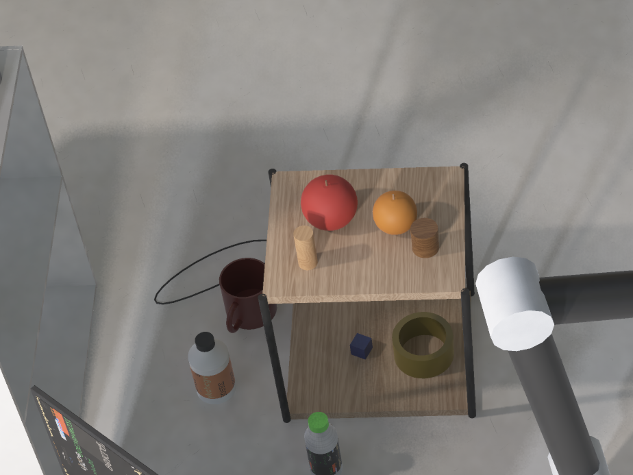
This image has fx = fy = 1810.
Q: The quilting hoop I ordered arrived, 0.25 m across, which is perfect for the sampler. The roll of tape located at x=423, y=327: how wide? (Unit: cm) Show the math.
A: Depth ≈ 286.6 cm
Endpoints: (393, 348), (453, 342)
Apparent span = √((453 - 393)² + (348 - 342)²) = 60 px
True span = depth · apparent span / focal length = 286.6 · 60 / 1810 = 9.5 cm
